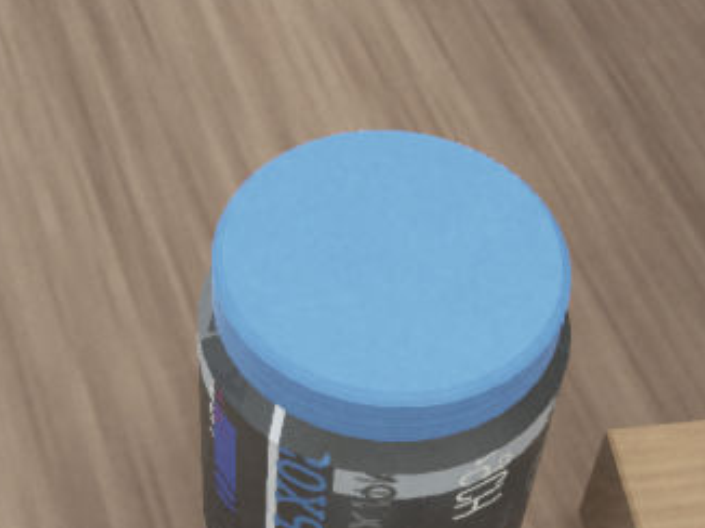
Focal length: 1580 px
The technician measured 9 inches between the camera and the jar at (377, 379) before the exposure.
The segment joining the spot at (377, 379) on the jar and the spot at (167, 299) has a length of 4 inches.
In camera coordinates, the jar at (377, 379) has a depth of 9 inches.
